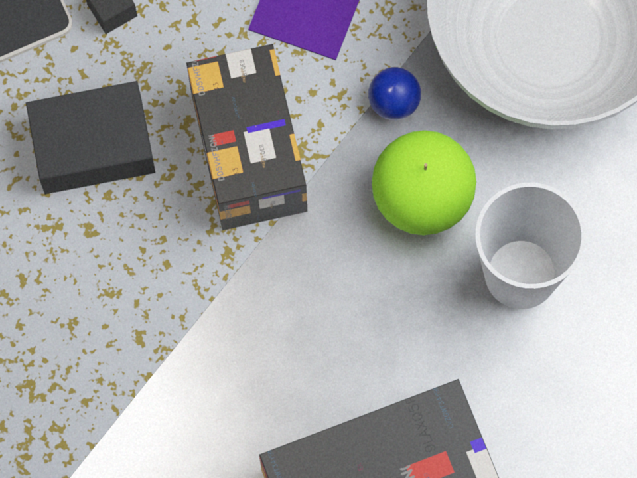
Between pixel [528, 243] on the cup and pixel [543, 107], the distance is 0.11 m.
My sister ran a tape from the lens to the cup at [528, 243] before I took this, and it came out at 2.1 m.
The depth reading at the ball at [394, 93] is 2.09 m.
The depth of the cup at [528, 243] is 2.1 m.
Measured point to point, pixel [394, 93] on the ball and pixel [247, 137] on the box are 0.12 m apart.
